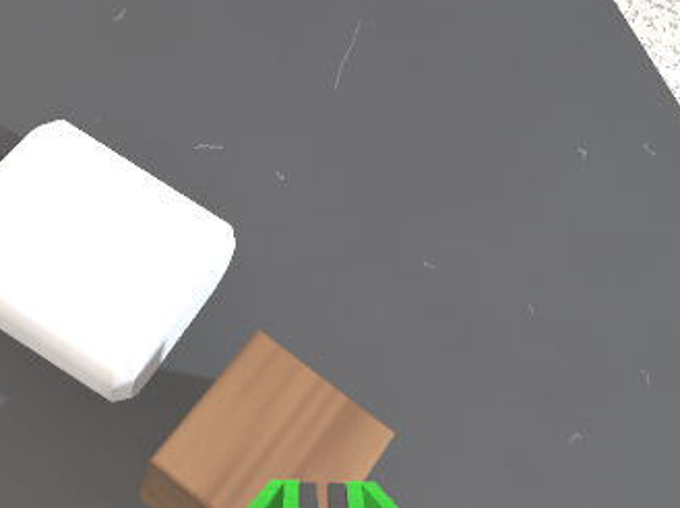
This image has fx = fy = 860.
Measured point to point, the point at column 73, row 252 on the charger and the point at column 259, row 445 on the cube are 5.1 cm apart.
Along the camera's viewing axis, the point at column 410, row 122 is 23.3 cm out.
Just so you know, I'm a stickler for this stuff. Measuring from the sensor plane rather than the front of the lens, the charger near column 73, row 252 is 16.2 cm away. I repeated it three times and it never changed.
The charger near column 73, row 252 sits 16.2 cm from the camera.
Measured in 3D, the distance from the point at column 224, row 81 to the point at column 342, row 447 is 10.9 cm.
